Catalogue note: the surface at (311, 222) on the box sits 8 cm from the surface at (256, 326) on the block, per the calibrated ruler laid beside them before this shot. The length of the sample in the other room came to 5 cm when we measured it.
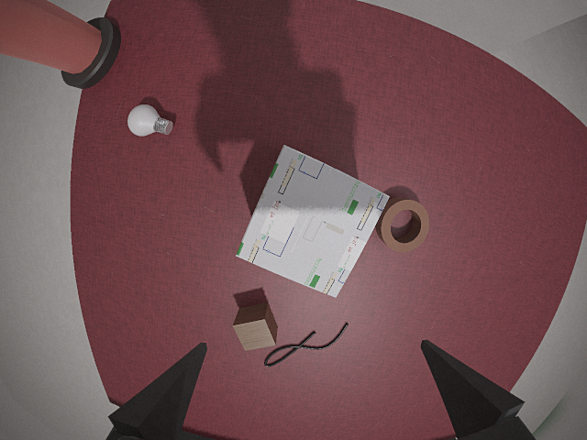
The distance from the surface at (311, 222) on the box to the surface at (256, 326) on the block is 8 cm.
